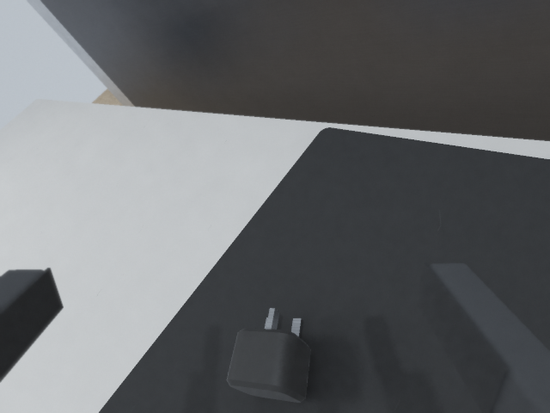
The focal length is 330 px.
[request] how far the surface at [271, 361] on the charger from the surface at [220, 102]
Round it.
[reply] 97 centimetres
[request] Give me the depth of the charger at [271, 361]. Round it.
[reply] 20 centimetres
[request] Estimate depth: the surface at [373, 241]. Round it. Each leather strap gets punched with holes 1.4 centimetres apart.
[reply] 26 centimetres
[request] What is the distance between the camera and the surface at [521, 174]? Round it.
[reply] 24 centimetres
